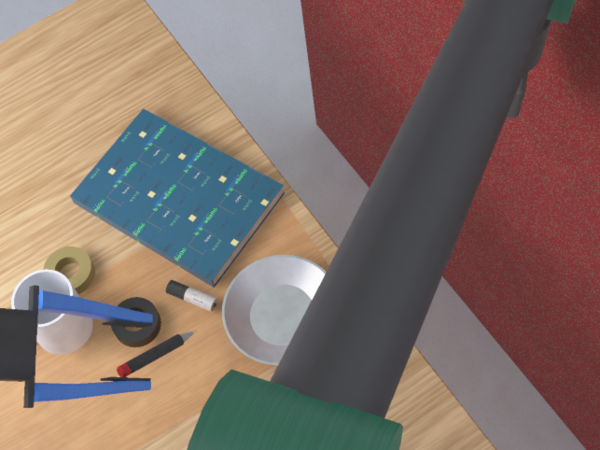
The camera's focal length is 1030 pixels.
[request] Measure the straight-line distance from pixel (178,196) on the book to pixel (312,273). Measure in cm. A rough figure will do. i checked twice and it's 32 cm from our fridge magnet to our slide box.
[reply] Somewhere around 21 cm.
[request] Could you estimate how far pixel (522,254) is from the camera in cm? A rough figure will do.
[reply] It's about 163 cm away.
